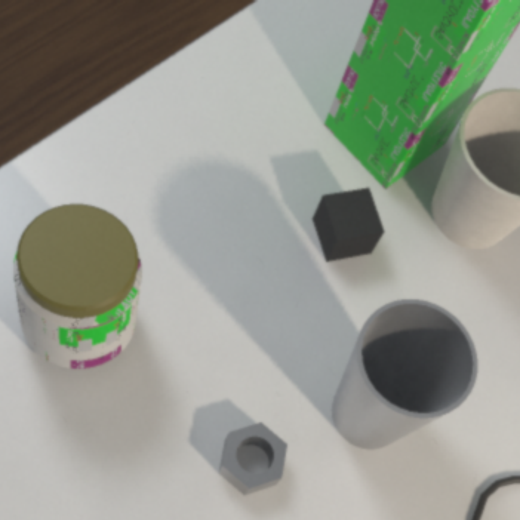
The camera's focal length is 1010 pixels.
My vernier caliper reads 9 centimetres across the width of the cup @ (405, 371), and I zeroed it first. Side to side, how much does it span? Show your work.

Actual span: about 9.0 cm (given)
There's nothing to calculate: the width is 9.0 cm.
